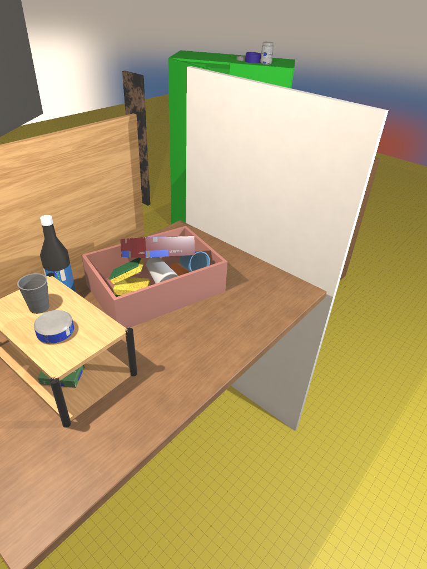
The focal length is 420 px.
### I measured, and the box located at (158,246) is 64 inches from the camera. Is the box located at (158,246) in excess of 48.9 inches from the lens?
Yep

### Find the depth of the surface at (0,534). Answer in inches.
~41.2 inches

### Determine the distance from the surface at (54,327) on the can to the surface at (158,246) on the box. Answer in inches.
~20.6 inches

